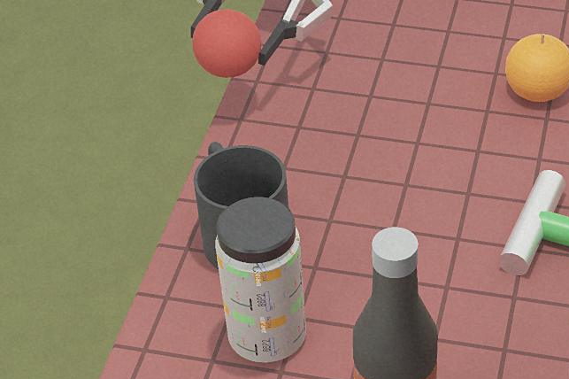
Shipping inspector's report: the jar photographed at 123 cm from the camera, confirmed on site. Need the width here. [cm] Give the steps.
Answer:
Depth = 123.0 cm (your figure)
Endpoints: (220, 284), (302, 274)
Size in pixels = sqrt((302 - 220)^2 + (284 - 274)^2) = 83 px
Focal length ≈ 1360 px
True size = depth * size in pixels / focal length = 123.0 * 83 / 1360 = 7.5 cm
